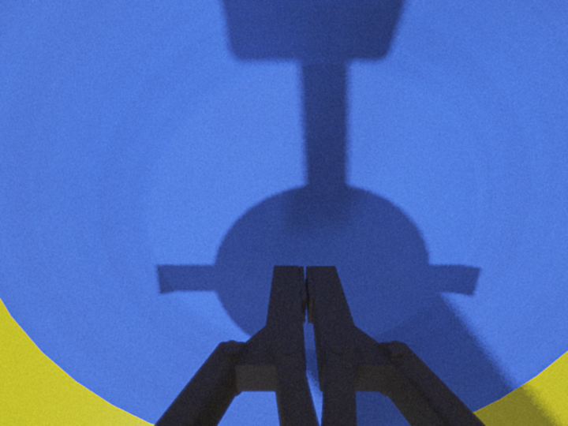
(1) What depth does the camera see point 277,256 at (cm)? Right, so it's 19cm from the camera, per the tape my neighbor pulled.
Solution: 19cm
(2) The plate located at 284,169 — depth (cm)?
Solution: about 16.6cm
